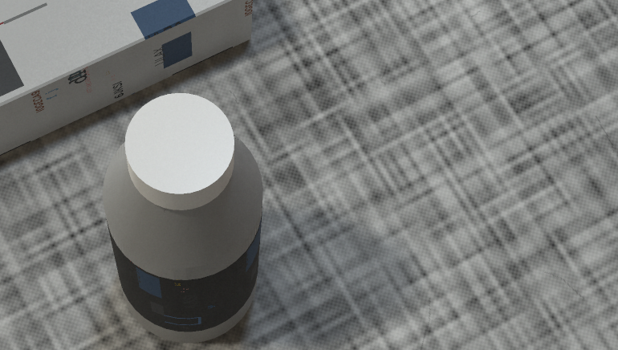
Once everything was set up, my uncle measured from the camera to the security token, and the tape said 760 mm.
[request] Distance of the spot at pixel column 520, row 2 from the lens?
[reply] 569 mm
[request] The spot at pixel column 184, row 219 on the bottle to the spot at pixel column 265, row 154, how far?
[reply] 125 mm
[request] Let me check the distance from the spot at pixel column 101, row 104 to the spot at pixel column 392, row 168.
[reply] 108 mm
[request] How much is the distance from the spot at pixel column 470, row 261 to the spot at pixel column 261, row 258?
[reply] 75 mm
